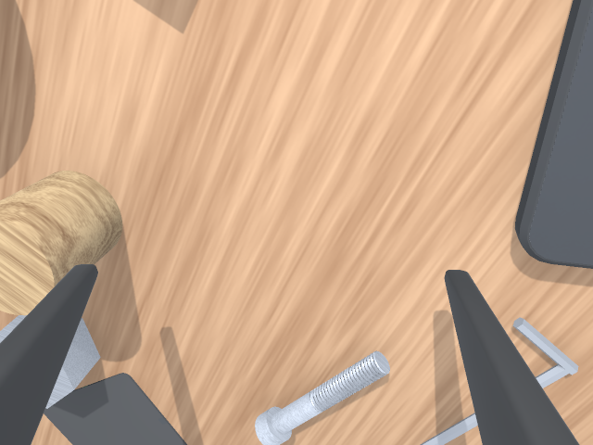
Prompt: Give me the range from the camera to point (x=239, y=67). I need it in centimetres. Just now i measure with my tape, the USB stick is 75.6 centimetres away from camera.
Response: 12.1 cm

